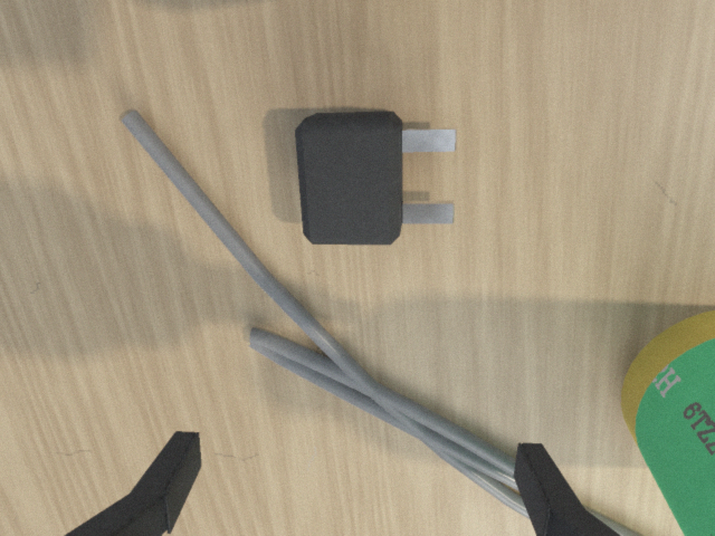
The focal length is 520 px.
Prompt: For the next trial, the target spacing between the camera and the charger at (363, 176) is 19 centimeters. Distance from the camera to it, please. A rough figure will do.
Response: Approximately 15 centimeters.

